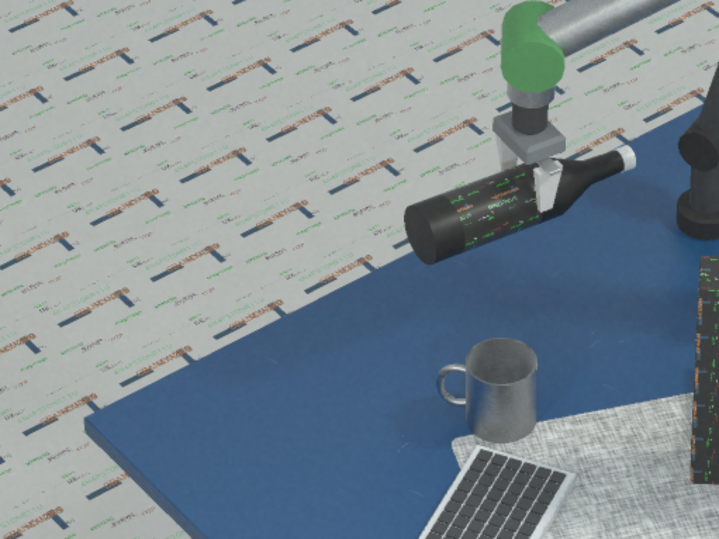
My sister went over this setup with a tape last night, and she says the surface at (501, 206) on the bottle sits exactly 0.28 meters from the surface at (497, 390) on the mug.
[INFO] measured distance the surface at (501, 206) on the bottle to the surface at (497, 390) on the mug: 0.28 meters
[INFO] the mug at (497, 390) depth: 5.24 meters
